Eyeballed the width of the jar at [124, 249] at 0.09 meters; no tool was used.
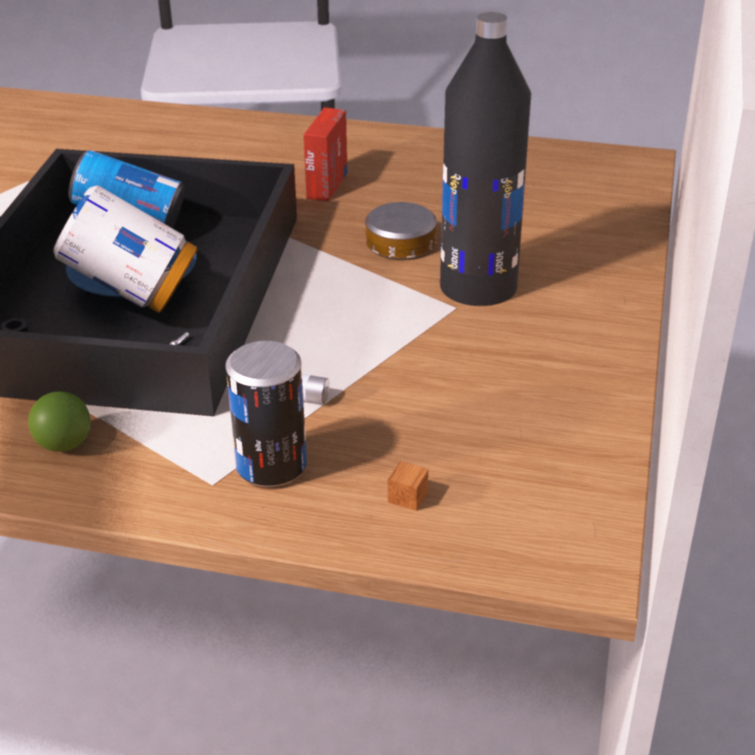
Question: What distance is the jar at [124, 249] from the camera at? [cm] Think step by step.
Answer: Physical size ≈ 8.6 cm
Edge pixels: (104, 286), (145, 213)
Size in the image = √((145 - 104)² + (286 - 213)²) = 84 px
Focal length ≈ 1230 px
Distance = focal length · physical size / size in the image = 1230 · 8.6 / 84 = 125.9 cm
